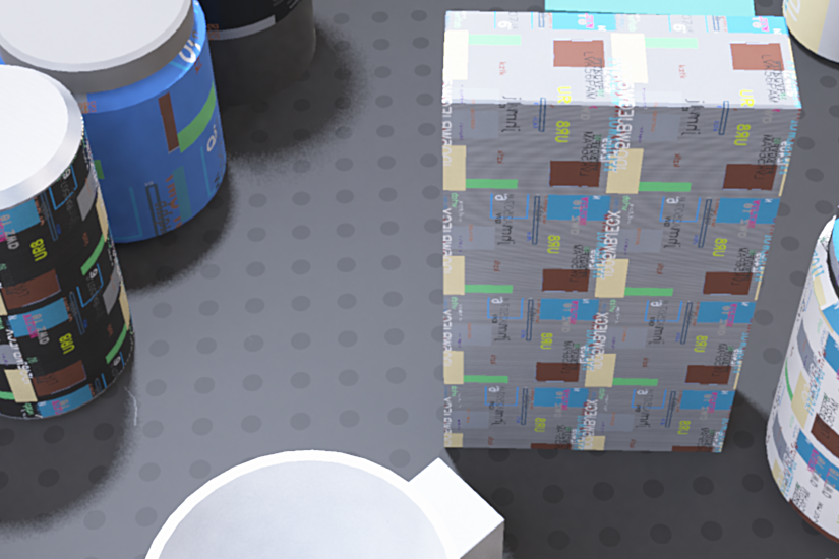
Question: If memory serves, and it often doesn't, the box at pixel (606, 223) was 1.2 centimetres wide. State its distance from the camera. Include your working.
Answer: Actual size ≈ 9.8 cm
Edge pixels: (444, 229), (771, 235)
Size in pixels = √((771 - 444)² + (235 - 229)²) = 327 px
Focal length ≈ 1590 px
Distance from the camera = focal length · actual size / size in pixels = 1590 · 9.8 / 327 = 47.7 cm
